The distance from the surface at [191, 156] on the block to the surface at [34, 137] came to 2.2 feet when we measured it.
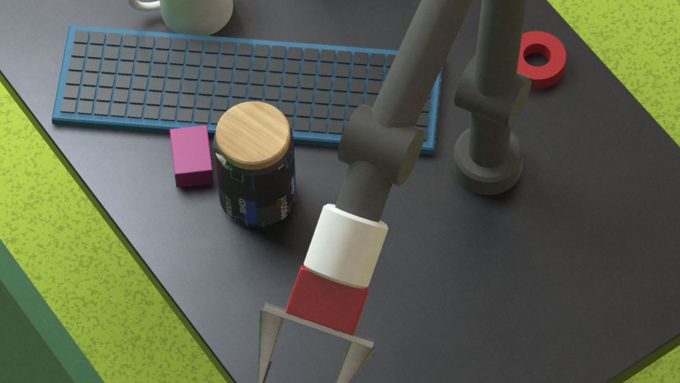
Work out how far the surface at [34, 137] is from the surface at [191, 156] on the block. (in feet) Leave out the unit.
2.2
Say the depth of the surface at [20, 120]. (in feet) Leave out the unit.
9.7
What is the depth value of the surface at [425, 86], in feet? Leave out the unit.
6.4
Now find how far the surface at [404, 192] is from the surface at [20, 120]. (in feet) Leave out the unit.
2.5
